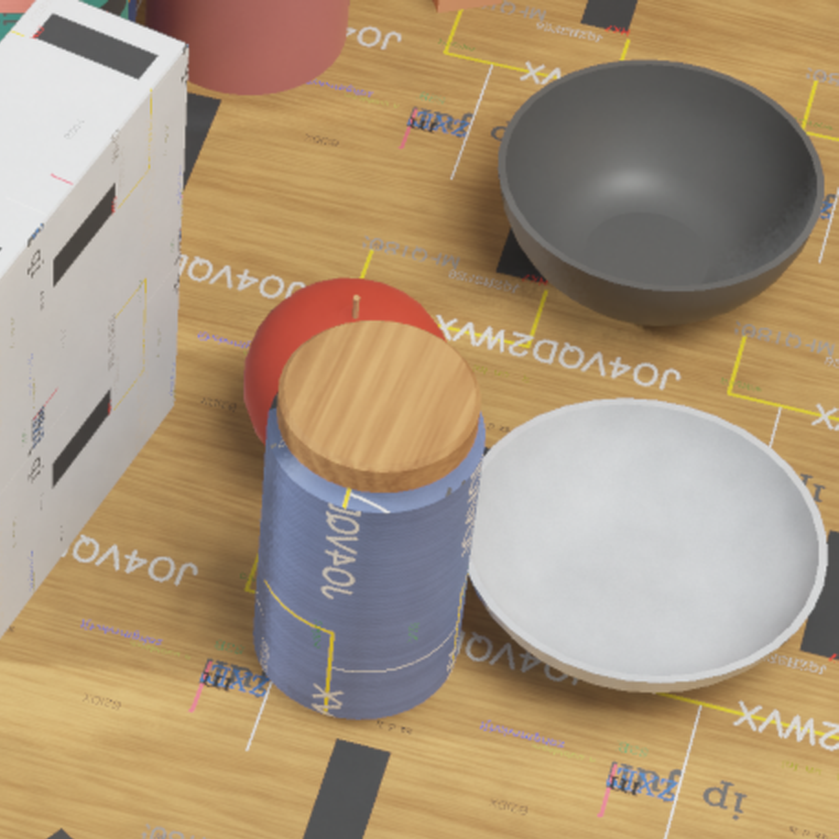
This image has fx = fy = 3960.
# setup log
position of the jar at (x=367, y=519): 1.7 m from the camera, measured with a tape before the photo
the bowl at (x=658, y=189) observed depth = 2 m.
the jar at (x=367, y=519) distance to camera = 1.7 m.
